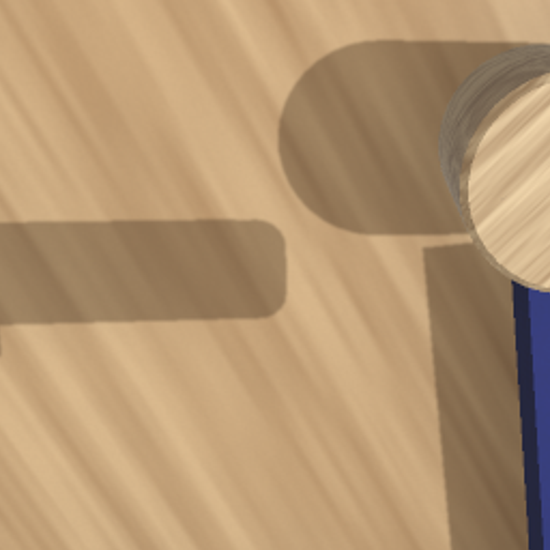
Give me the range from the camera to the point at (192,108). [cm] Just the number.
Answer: 16
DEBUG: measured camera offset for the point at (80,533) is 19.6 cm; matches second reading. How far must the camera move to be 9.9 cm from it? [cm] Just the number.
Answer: 9.7
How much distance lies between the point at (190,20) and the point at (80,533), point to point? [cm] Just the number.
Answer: 11.1
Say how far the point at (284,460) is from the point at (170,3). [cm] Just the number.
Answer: 9.4
